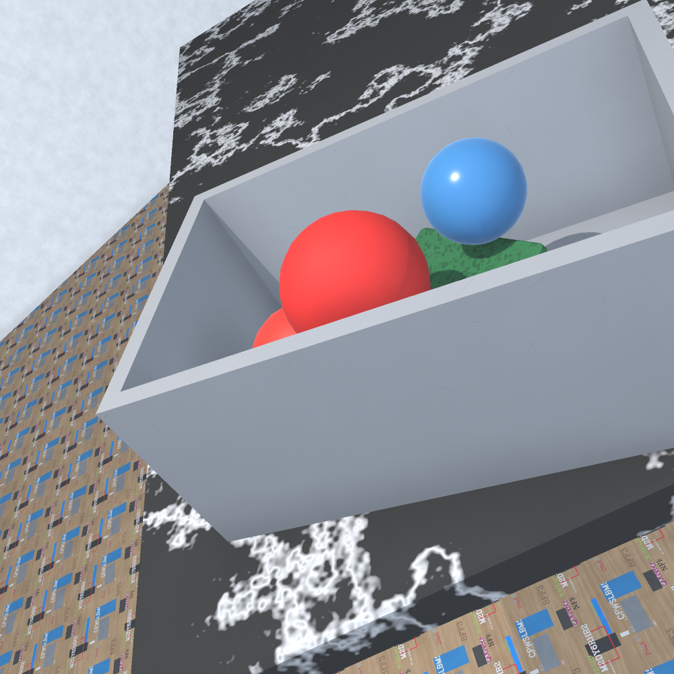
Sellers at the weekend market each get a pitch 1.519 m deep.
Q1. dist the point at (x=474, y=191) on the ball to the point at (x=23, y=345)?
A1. 3.233 m

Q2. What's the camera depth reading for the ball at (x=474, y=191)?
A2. 0.38 m

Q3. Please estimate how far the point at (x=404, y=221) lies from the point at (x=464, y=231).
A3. 0.114 m

